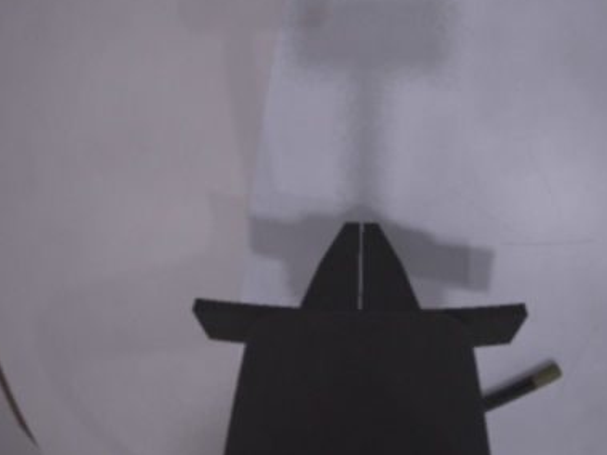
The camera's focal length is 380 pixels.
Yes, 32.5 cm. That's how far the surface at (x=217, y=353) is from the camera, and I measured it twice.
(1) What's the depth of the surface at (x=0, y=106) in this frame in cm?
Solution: 44.1 cm.
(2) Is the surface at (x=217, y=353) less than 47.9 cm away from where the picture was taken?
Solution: Yes.
